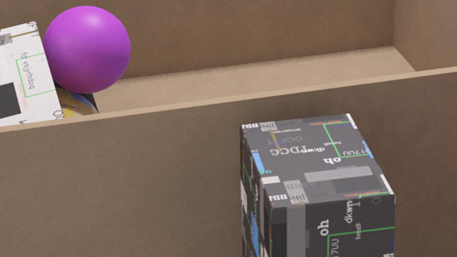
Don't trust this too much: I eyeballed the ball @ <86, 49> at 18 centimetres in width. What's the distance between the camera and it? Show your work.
Physical span ≈ 6.3 cm
Opposite edges: (47, 61), (128, 37)
Apparent span = √((128 − 47)² + (61 − 37)²) = 84 px
Focal length ≈ 1240 px
Depth = focal length × physical span / apparent span = 1240 × 6.3 / 84 = 93.0 cm
